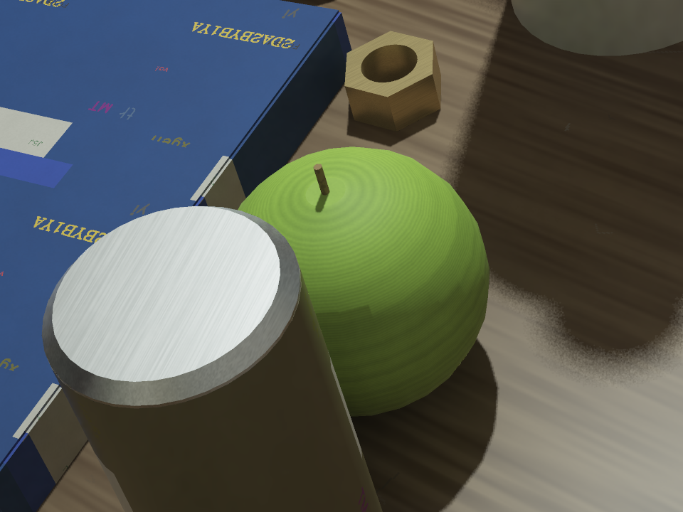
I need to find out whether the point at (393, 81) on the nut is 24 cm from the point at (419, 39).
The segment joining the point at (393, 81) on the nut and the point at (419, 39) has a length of 2.3 cm.
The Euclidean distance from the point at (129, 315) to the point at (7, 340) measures 15.2 cm.
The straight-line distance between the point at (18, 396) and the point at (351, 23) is 21.9 cm.
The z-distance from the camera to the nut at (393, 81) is 64.2 cm.
